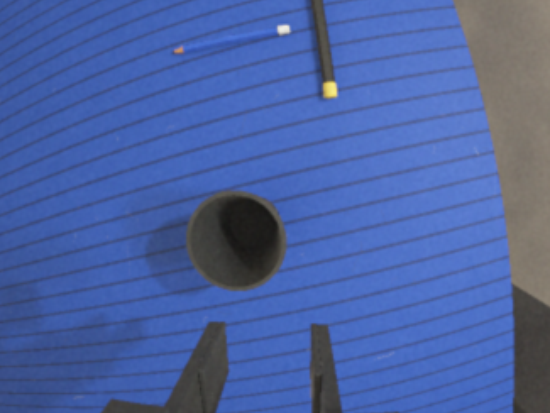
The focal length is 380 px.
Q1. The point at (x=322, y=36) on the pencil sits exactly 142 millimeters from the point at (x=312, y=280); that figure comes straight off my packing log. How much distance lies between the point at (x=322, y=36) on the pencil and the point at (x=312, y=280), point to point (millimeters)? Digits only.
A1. 142

